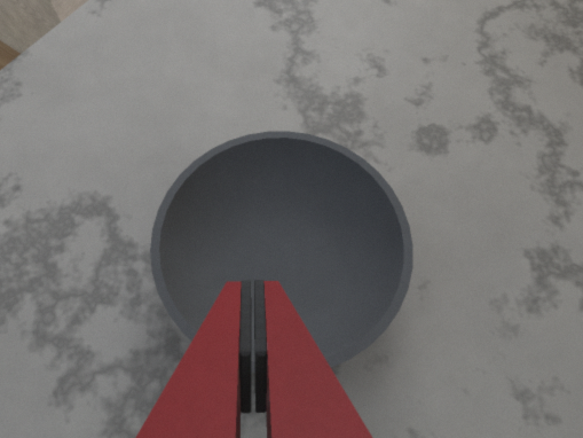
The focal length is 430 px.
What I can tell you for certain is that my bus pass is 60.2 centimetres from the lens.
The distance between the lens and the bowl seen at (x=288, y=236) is 16.4 centimetres.
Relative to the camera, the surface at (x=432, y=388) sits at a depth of 14.8 centimetres.
